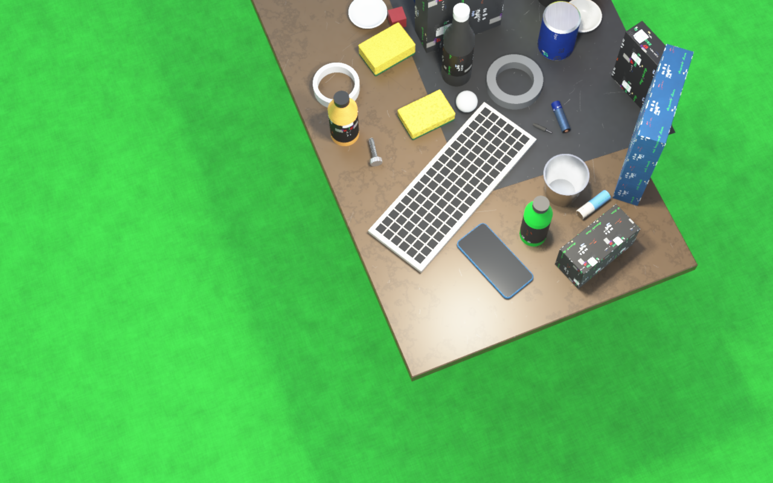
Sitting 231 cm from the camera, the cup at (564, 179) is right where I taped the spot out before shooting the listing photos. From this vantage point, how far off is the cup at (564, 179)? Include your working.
Depth = 231.0 cm (your figure)
Answer: 231.0 cm
